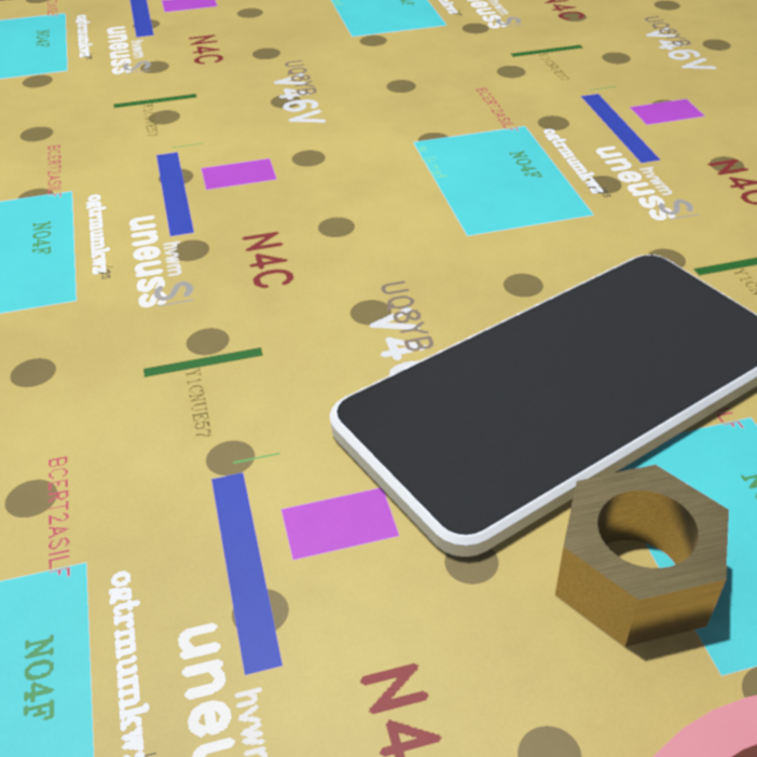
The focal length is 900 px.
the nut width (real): 3.8 centimeters
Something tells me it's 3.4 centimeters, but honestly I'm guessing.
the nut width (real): 3.8 centimeters
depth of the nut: 23.7 centimeters
